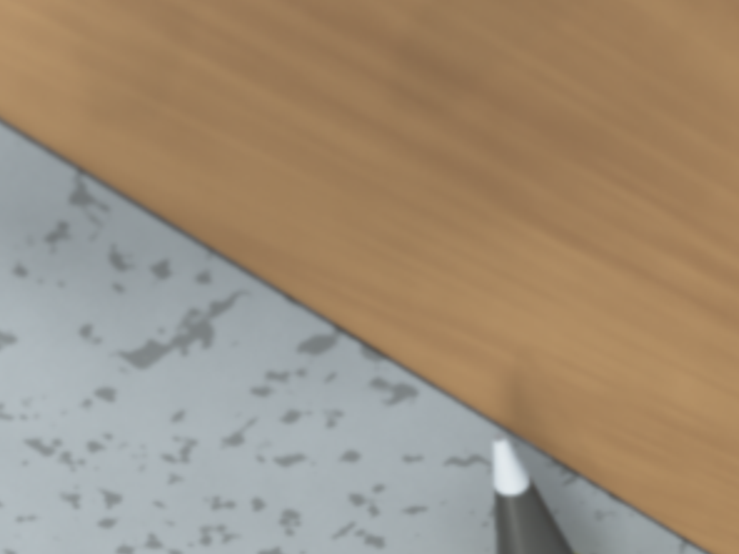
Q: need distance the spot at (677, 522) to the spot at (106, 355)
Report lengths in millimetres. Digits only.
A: 103
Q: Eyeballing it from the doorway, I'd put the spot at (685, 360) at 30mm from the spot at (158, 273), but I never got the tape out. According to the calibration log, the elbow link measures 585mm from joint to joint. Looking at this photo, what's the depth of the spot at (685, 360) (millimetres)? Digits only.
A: 180
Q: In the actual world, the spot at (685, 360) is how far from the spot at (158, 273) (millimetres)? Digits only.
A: 79
